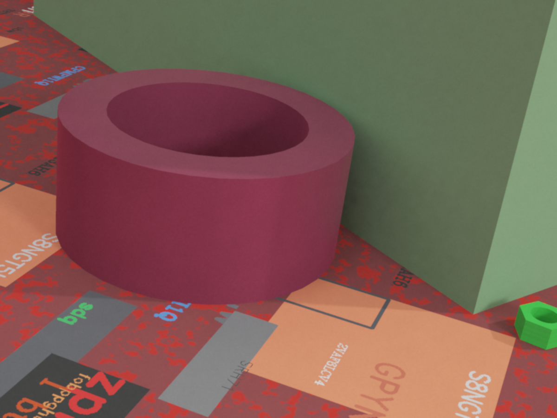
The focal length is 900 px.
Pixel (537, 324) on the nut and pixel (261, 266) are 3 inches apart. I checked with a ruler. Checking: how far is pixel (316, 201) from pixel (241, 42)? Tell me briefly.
Straight-line distance, pixel (316, 201) to pixel (241, 42): 4 inches.
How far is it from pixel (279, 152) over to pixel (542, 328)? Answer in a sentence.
Measured point to point, pixel (279, 152) and pixel (542, 328) are 3.4 inches apart.
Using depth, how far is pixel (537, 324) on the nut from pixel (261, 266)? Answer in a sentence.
The straight-line distance between pixel (537, 324) on the nut and pixel (261, 266) is 3 inches.
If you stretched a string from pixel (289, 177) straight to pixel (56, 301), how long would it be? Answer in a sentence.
Taking depth into account, pixel (289, 177) and pixel (56, 301) are 2.7 inches apart.
